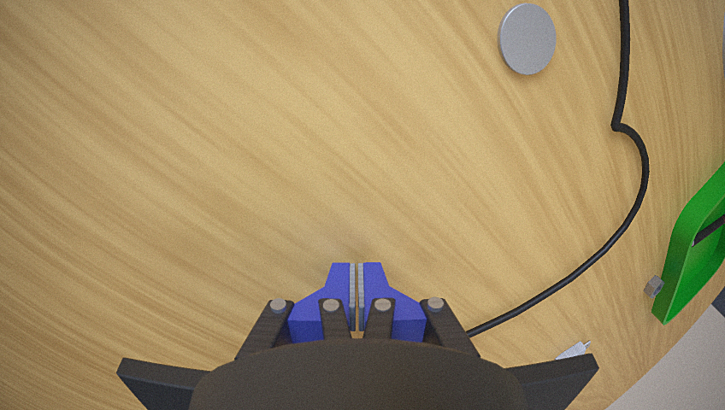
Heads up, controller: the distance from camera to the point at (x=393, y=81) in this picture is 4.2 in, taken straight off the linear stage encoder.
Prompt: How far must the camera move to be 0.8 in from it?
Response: Going by the figure you gave, it's 3.4 in.

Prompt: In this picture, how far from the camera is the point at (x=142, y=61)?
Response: Depth: 3.3 in.

